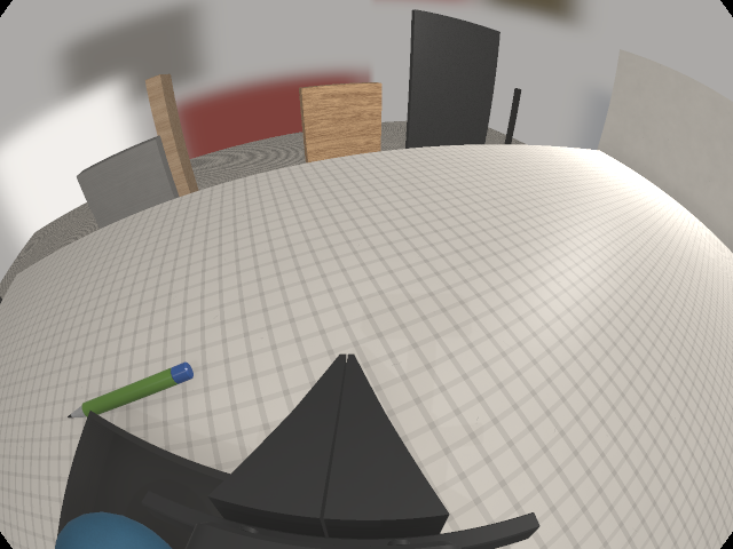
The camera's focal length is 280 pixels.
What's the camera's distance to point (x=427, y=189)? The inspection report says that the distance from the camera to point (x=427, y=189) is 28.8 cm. 28.8 cm.
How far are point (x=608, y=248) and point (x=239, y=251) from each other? 36.5 cm.
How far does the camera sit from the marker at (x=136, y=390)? 10.9 cm.
